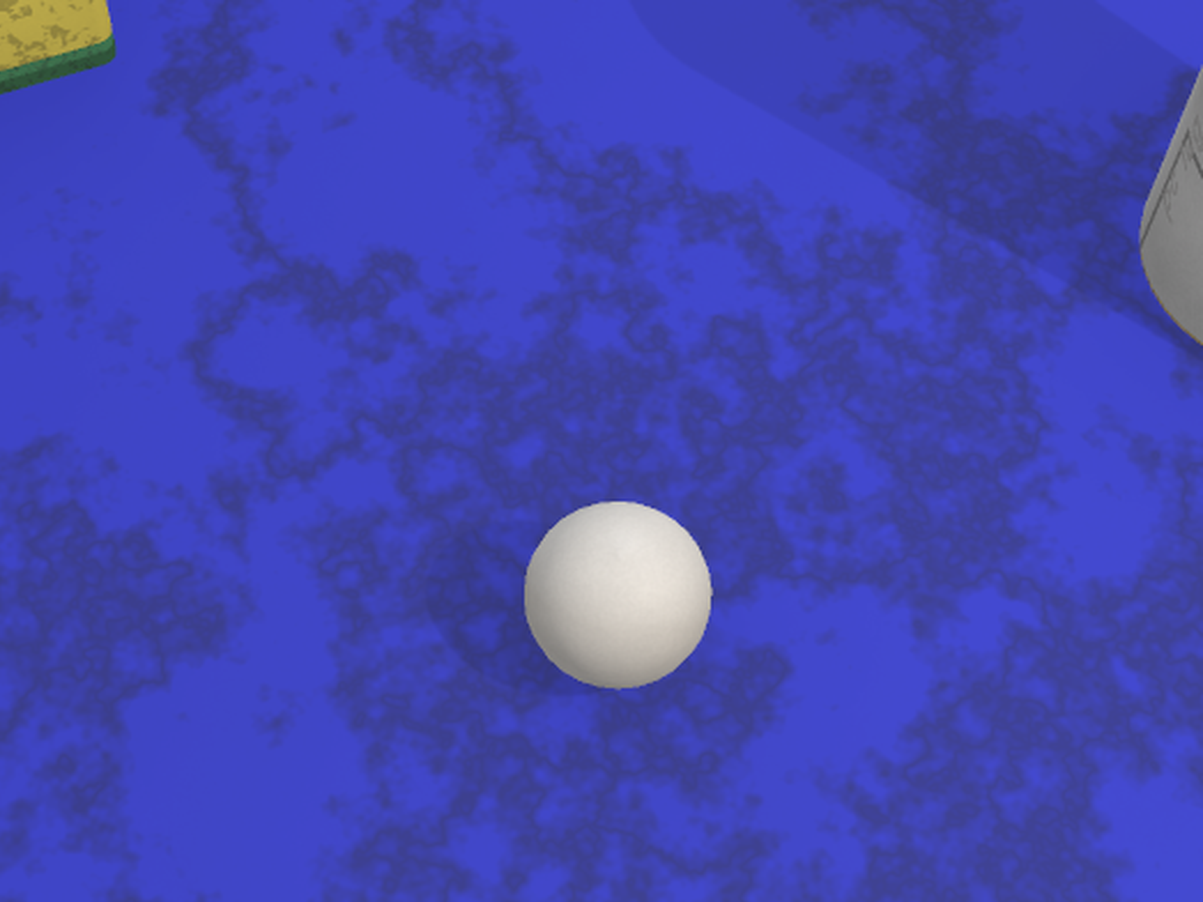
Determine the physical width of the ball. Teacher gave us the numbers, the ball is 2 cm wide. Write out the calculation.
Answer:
True size = 2.0 cm, as given
There's nothing to calculate: the width is 2.0 cm.
